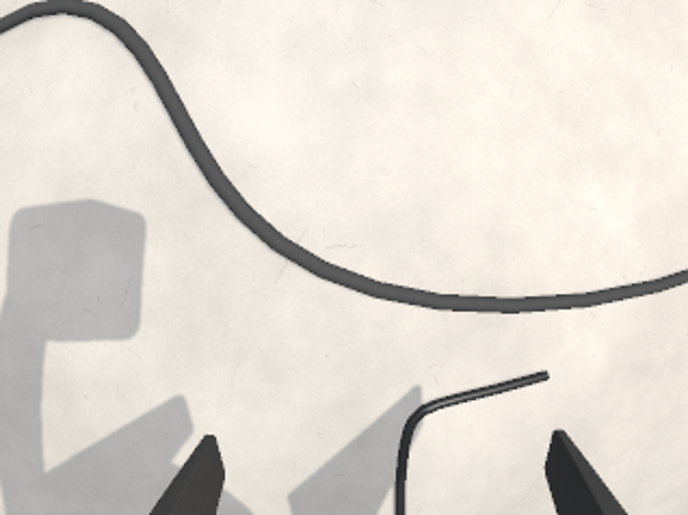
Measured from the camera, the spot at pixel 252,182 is 6.7 in away.
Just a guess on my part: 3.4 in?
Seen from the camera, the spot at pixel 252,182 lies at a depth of 6.7 in.
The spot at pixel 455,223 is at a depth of 7.2 in.
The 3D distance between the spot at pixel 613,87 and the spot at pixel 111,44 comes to 7.9 in.
